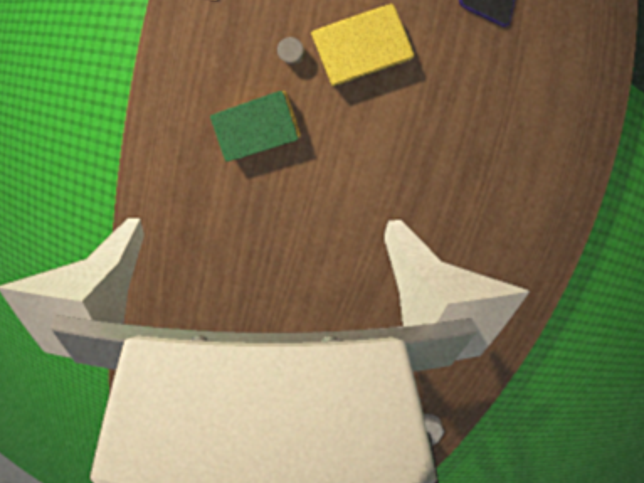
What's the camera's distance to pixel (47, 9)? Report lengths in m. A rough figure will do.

~0.95 m.

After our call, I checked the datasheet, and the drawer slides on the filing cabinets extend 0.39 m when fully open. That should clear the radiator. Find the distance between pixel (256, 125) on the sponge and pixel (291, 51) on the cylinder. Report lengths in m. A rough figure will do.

~0.09 m.

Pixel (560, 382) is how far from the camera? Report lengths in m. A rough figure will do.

~1.52 m.

